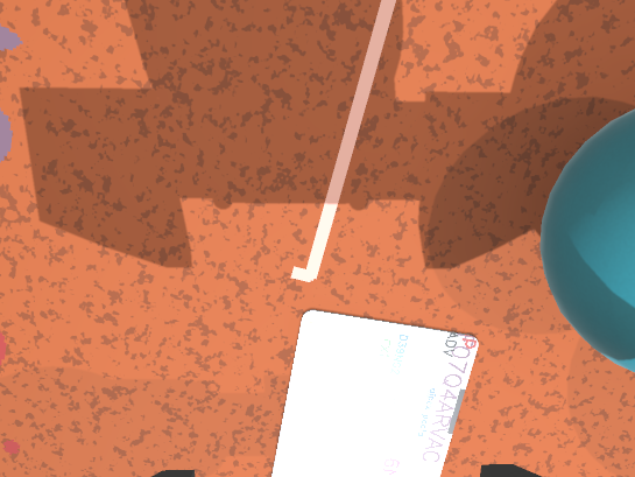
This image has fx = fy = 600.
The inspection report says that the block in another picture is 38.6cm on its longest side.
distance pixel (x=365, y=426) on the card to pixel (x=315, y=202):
7.4cm.
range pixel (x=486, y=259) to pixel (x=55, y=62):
12.9cm.
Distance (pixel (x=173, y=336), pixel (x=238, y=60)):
8.2cm.
